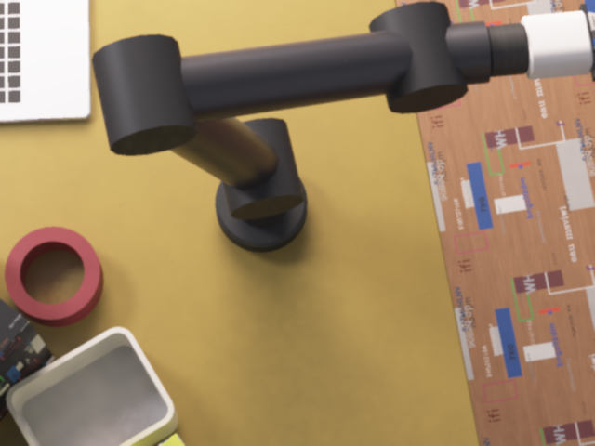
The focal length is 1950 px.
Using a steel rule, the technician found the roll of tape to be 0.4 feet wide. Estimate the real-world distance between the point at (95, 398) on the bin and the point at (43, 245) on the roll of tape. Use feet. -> ~0.7 feet
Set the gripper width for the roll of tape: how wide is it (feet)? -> 0.4 feet
